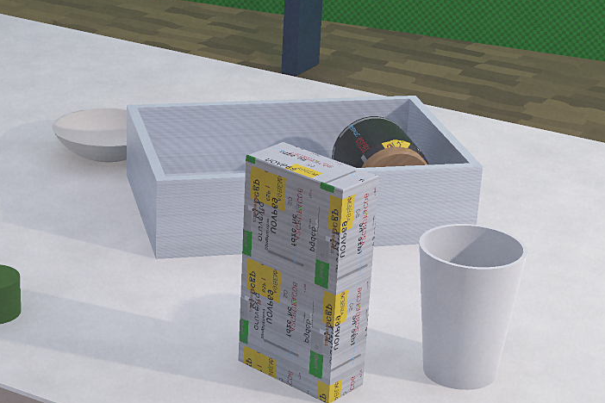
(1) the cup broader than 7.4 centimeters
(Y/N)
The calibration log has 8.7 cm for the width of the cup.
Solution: Y
